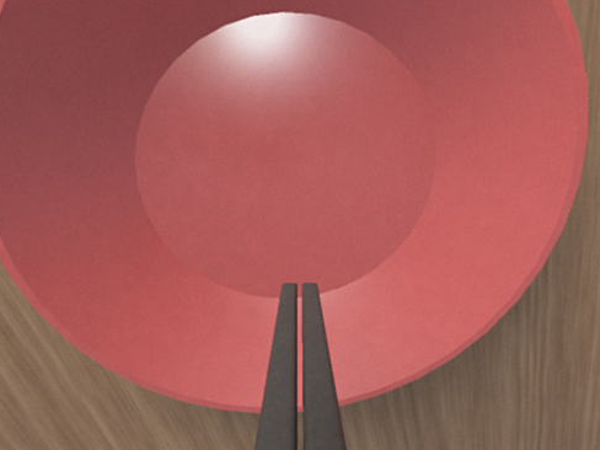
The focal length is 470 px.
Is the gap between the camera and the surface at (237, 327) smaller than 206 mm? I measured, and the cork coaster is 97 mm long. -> Yep.
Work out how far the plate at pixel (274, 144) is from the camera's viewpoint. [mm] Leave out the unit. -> 148
